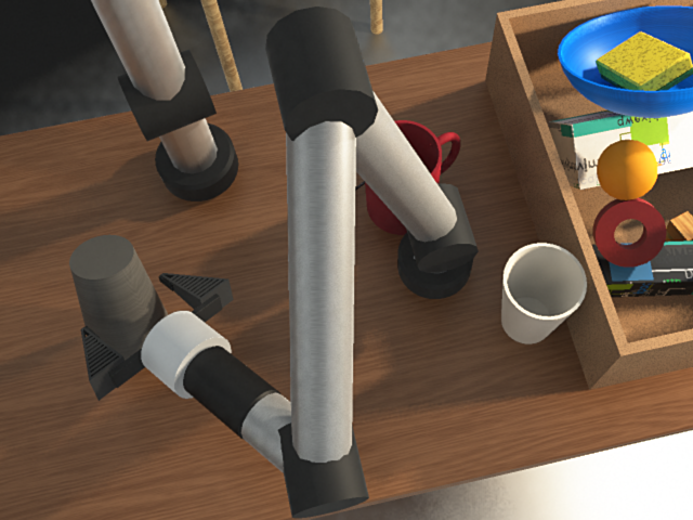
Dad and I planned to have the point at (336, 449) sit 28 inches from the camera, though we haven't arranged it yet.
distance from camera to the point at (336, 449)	23.3 inches
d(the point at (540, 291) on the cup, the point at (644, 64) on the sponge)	10.1 inches
